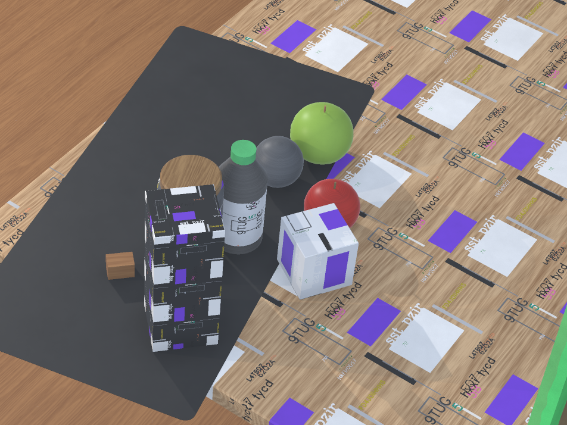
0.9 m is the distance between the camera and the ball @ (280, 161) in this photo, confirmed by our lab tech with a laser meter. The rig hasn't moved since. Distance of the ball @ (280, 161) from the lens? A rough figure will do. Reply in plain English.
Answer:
The depth of the ball @ (280, 161) is 0.9 m.
